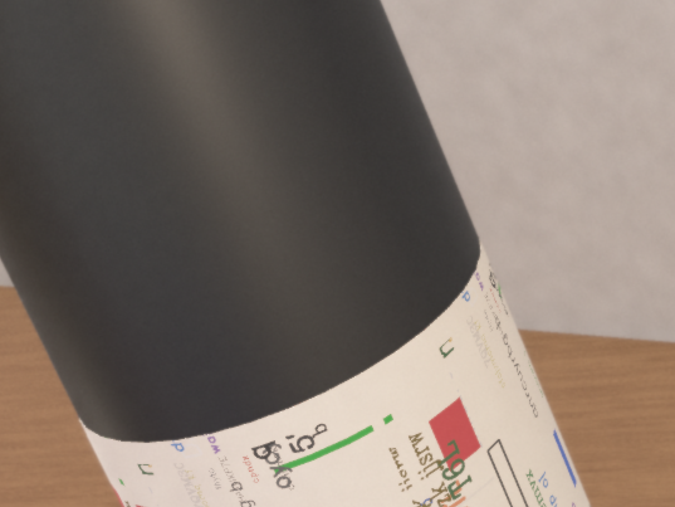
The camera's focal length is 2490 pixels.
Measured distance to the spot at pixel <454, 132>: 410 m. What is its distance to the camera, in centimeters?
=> I think there's been a mix-up: it looks like 411.5 cm, not 410 m.
